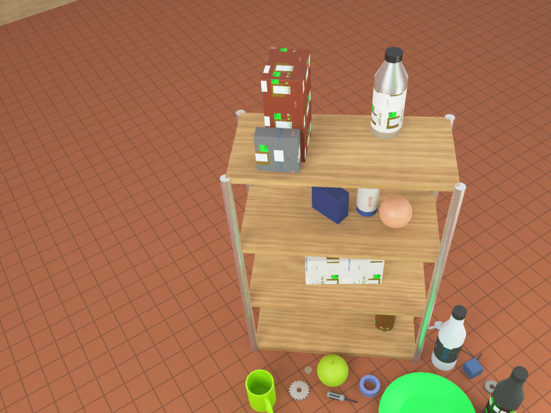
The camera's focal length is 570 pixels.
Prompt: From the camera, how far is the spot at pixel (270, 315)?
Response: About 154.6 cm.

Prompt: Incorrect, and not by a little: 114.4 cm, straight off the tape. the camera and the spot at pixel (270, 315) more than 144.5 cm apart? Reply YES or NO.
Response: NO

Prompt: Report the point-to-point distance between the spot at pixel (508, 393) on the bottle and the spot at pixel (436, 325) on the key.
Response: 23.5 cm

